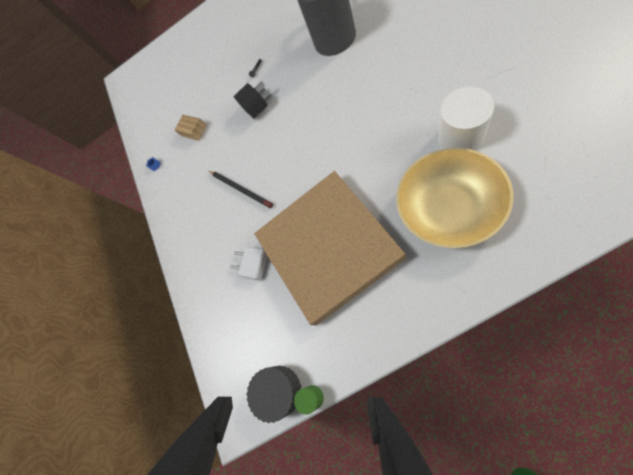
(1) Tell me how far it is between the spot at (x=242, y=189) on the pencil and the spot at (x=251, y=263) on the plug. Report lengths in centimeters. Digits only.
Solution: 11.5
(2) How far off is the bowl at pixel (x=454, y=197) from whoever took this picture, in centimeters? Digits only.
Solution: 36.8
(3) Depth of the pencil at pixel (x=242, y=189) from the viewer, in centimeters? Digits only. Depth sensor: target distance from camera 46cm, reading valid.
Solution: 46
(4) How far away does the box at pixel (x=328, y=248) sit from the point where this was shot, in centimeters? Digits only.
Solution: 37.7
